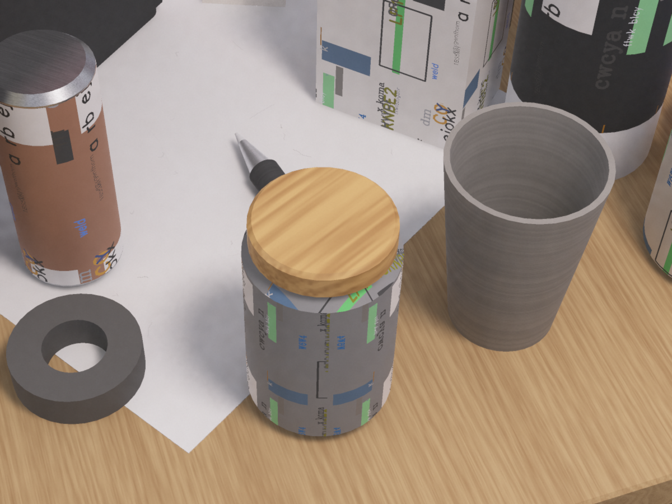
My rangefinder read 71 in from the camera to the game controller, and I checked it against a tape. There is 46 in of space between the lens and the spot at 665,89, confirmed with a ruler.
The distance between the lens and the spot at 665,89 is 46 in.
